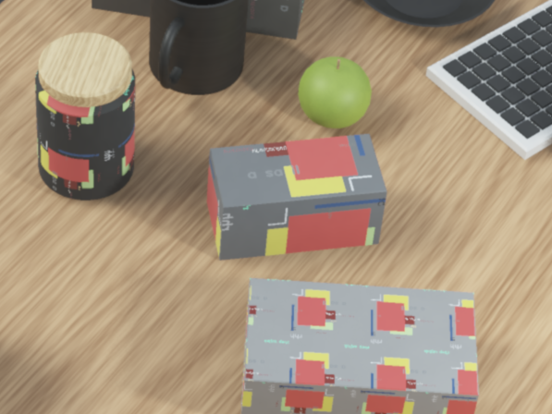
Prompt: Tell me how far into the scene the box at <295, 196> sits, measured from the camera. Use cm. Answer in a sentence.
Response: The camera sees the box at <295, 196> at a depth of 155 centimeters.

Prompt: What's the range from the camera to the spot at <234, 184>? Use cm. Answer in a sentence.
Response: Along the camera's viewing axis, the spot at <234, 184> is 156 centimeters out.

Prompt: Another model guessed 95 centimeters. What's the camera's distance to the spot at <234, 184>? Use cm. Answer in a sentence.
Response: The distance from the camera to the spot at <234, 184> is 156 centimeters.

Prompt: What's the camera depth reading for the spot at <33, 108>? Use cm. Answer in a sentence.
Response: Seen from the camera, the spot at <33, 108> lies at a depth of 169 centimeters.

